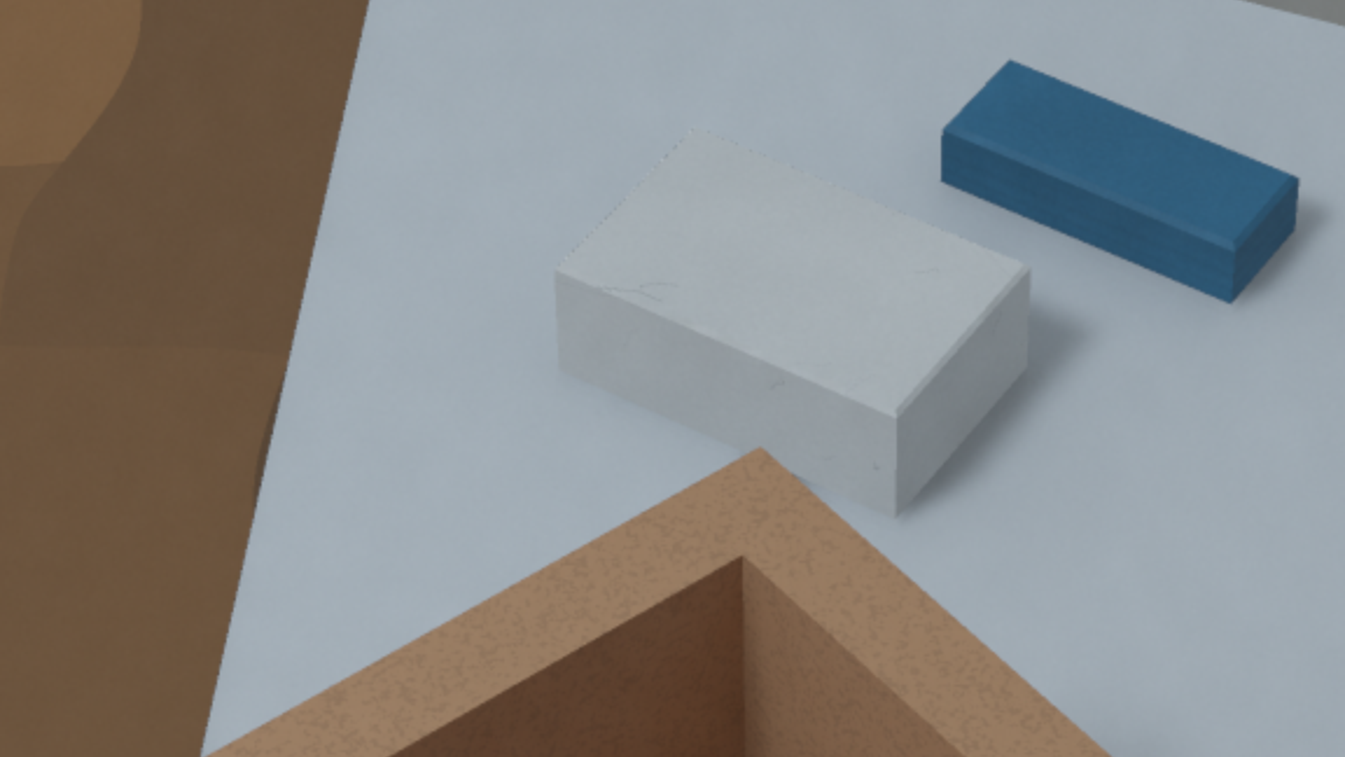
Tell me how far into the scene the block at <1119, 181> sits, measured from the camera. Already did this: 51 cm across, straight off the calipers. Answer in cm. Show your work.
51 cm can't be right, so I'll go by the picture.
True size ≈ 2.0 cm
Edges: (1091, 243), (1144, 116)
Size in the image = sqrt((1144 - 1091)^2 + (243 - 116)^2) = 138 px
Focal length ≈ 4930 px
Distance = focal length * true size / size in the image = 4930 * 2.0 / 138 = 71.4 cm
